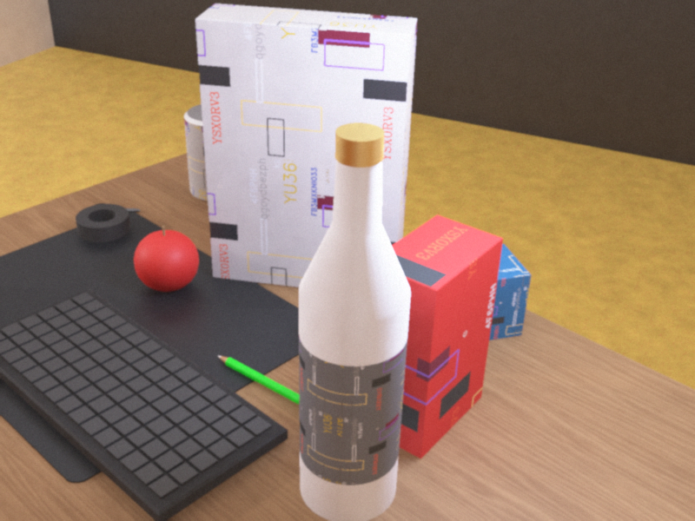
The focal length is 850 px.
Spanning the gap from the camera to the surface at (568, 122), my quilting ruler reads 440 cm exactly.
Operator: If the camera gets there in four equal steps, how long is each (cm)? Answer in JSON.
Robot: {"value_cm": 110}
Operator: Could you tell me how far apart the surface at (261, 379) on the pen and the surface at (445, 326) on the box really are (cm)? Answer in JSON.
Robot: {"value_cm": 25.6}
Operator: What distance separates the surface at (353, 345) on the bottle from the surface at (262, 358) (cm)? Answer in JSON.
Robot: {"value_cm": 33.9}
